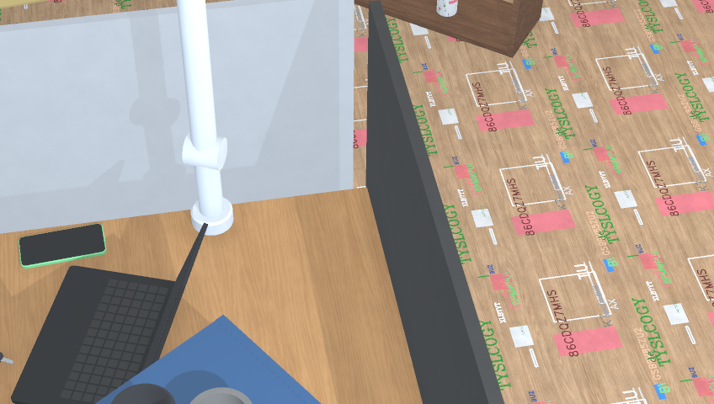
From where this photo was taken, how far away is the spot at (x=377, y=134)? 235 centimeters
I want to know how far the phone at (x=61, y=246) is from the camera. 245 centimeters
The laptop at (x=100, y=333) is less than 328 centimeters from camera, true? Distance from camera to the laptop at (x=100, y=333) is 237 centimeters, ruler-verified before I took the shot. yes
